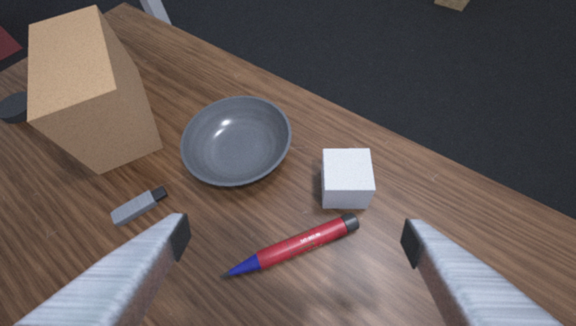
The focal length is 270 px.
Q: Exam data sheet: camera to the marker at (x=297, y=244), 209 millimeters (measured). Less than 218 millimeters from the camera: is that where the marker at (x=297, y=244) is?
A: yes
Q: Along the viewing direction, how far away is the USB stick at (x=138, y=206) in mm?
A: about 240 millimeters
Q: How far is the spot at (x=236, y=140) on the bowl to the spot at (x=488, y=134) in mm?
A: about 1072 millimeters
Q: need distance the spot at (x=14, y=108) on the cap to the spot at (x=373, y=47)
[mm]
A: about 1311 millimeters
